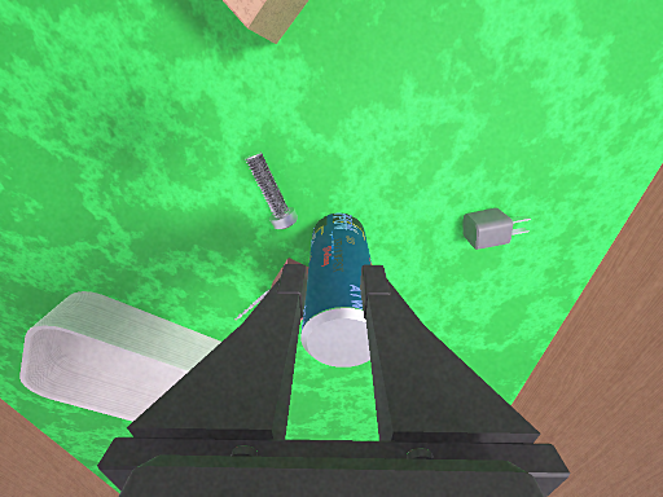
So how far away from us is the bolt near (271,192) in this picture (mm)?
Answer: About 233 mm.
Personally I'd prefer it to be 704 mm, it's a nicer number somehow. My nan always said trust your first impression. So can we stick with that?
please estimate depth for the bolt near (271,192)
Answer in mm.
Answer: About 233 mm.
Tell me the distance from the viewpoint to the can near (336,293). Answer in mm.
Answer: About 165 mm.
